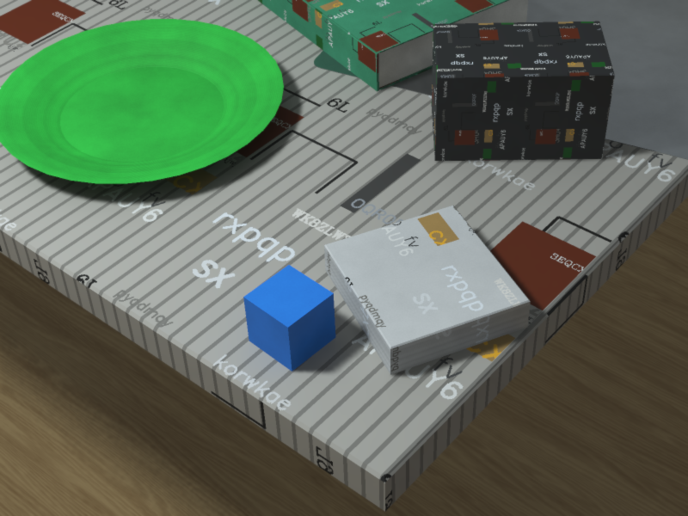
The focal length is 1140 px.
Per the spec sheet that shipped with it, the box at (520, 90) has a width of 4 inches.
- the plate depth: 29 inches
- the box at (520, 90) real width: 4 inches
